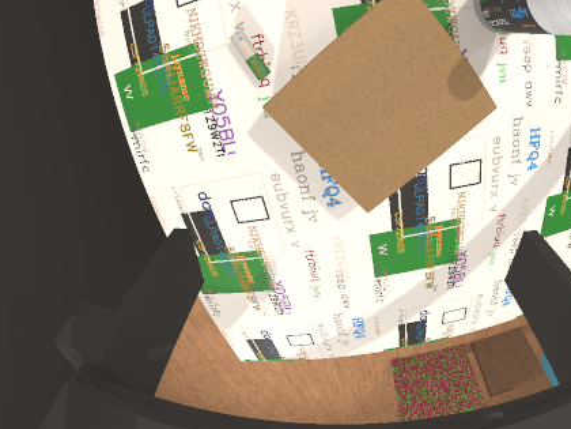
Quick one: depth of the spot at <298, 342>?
0.472 meters, roughly.
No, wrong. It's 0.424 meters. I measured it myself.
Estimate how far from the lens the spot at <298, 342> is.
No need to estimate: it's 0.424 meters.
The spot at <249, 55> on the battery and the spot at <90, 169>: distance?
Straight line: 0.389 meters.
